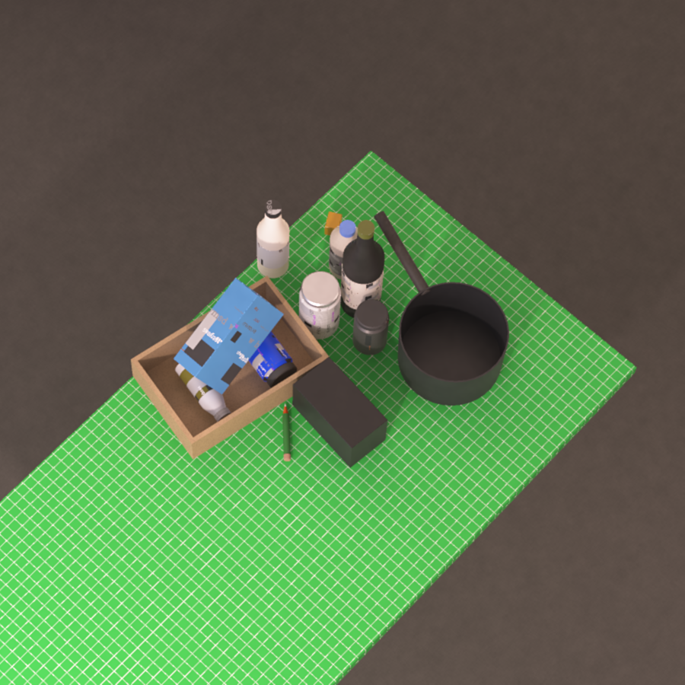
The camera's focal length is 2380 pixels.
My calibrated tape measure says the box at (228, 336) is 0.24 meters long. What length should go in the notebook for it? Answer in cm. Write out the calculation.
Physical size: about 24.0 cm (as stated)
There's nothing to calculate: the length is 24.0 cm.
